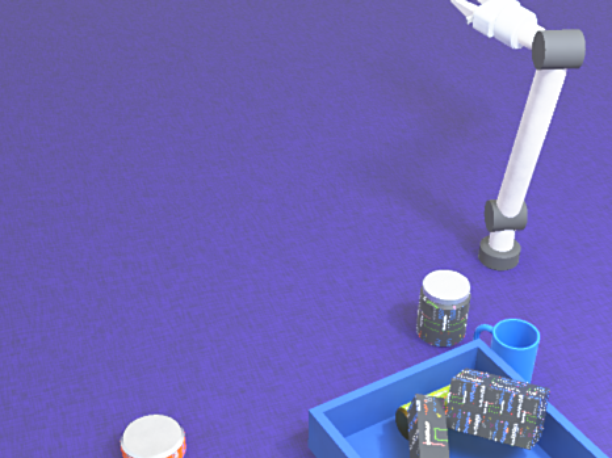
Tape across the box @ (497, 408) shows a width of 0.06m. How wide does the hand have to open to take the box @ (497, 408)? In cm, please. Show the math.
Real size: about 6.0 cm (as stated)
There's nothing to calculate: the width is 6.0 cm.
